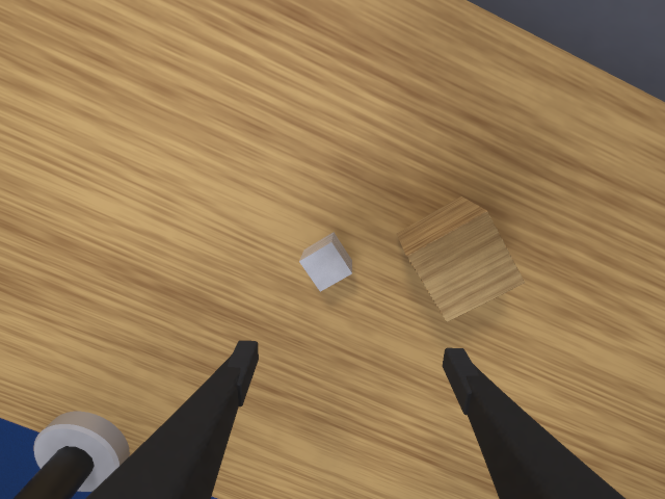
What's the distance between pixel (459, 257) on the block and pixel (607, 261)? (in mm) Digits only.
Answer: 149
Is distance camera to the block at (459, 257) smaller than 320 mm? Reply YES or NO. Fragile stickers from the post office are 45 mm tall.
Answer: YES
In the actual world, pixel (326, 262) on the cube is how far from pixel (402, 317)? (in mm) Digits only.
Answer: 94
